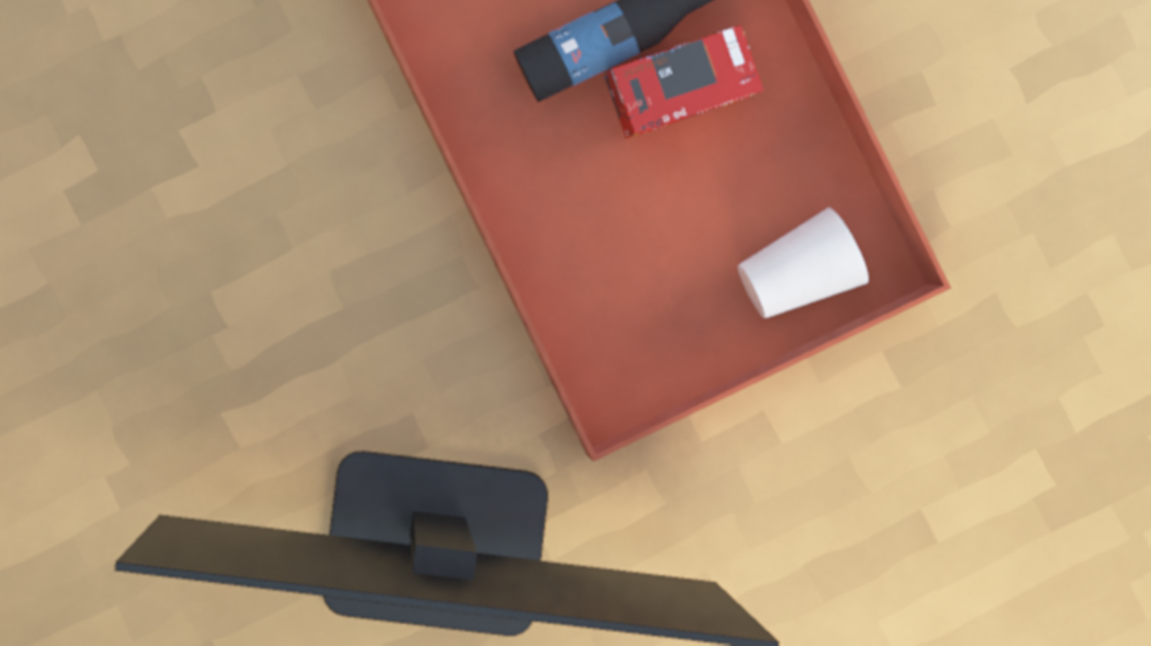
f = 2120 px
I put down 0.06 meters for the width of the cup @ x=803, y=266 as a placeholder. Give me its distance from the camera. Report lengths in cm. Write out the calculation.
Actual size: about 6.9 cm
Opposite edges: (785, 236), (816, 298)
Size in the image = sqrt((816 - 785)^2 + (298 - 236)^2) = 69 px
Depth = focal length * actual size / size in the image = 2120 * 6.9 / 69 = 212.0 cm
